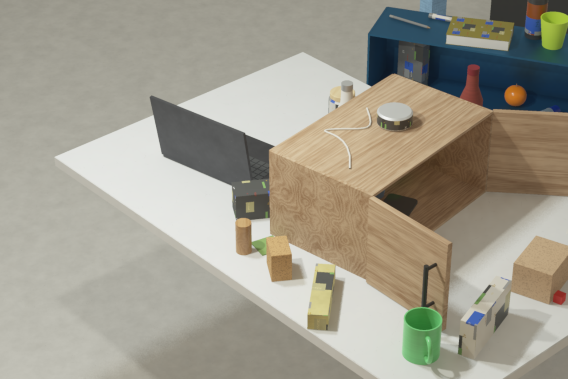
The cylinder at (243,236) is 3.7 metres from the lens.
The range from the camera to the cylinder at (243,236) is 3.7 metres.
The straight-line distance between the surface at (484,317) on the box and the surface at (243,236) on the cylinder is 0.69 metres.
